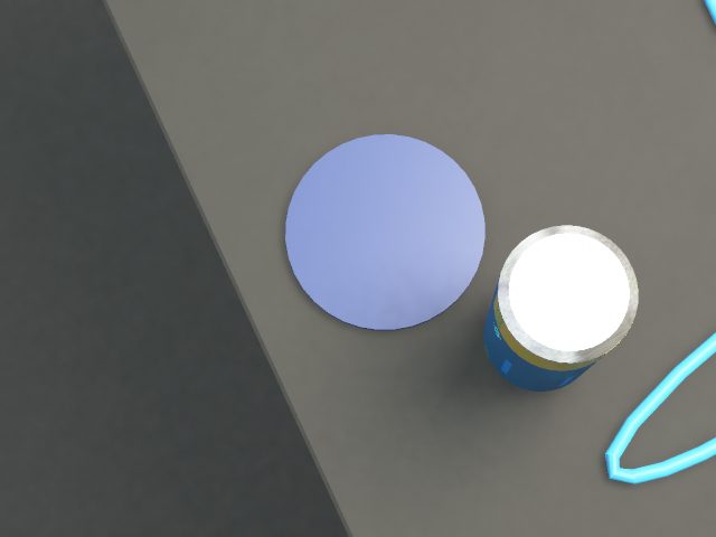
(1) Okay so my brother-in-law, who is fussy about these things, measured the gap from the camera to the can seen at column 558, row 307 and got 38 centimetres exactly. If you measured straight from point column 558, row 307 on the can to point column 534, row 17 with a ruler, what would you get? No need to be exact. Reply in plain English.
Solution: Straight line: 17 centimetres.
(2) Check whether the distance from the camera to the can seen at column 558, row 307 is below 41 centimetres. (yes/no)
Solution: Yes.
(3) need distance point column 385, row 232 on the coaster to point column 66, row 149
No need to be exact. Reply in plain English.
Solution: 62 centimetres
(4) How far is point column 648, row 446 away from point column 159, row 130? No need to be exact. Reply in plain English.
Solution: 66 centimetres
